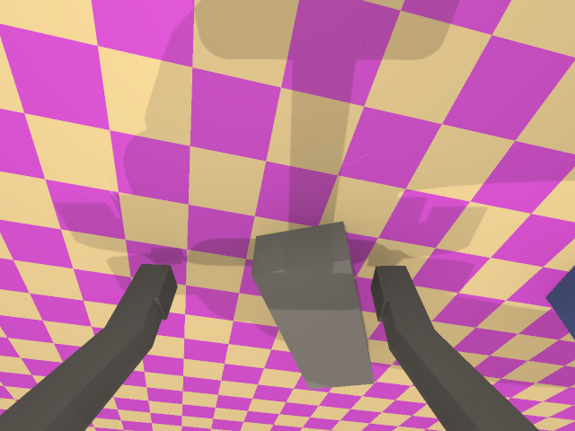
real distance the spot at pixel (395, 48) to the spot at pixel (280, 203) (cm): 5.3
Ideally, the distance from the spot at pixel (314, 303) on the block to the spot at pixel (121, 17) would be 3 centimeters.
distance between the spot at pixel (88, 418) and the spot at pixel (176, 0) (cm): 10.3
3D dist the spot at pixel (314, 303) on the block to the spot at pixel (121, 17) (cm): 9.5
